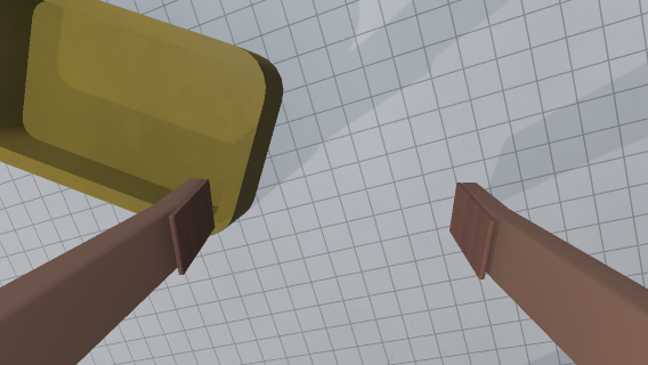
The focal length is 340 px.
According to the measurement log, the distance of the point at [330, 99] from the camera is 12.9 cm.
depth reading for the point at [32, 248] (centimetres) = 16.9
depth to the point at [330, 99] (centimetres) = 12.9
